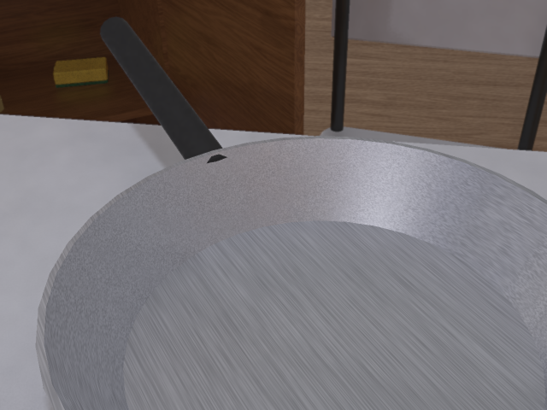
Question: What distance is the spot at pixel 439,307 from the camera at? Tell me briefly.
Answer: The camera is 30.3 centimetres from the spot at pixel 439,307.

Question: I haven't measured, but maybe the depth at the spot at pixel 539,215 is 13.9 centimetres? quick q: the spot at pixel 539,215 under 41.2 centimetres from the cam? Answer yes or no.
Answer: Yes

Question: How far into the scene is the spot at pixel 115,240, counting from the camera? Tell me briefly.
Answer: That's 30.4 centimetres.

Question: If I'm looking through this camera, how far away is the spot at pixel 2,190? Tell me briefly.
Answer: 40.3 centimetres, roughly.

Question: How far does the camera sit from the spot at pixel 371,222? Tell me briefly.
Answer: Somewhere near 35.9 centimetres.

